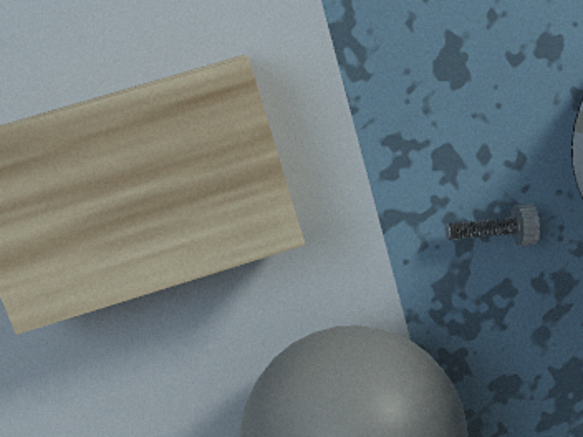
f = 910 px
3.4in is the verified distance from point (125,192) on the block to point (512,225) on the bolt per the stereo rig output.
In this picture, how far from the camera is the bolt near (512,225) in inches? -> 8.1in
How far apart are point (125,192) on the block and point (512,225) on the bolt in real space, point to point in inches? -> 3.4in
